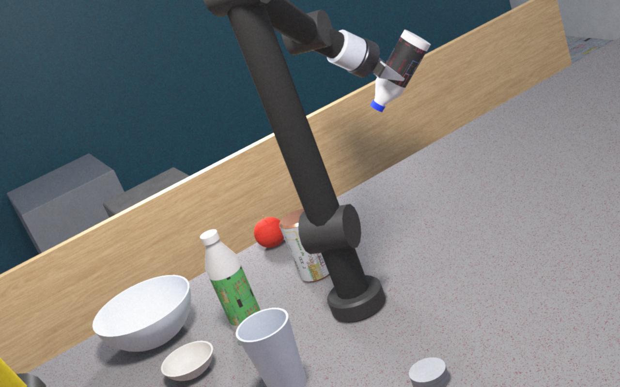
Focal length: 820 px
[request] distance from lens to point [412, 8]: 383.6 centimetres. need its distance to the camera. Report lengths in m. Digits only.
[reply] 3.836
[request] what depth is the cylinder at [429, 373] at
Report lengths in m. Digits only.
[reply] 0.86
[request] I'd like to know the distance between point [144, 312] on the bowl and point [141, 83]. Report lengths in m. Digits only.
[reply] 2.345
